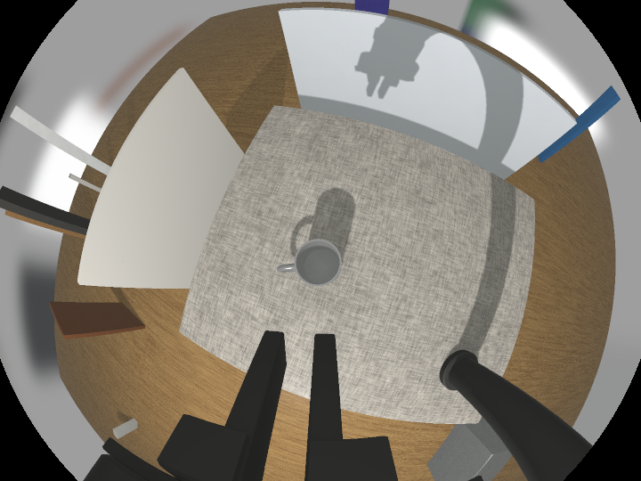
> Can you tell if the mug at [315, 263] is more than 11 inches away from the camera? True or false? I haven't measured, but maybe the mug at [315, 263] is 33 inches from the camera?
true
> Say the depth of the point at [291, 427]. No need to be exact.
43 inches
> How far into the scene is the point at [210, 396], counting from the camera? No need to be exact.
46 inches
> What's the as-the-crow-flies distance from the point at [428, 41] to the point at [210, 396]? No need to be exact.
84 inches
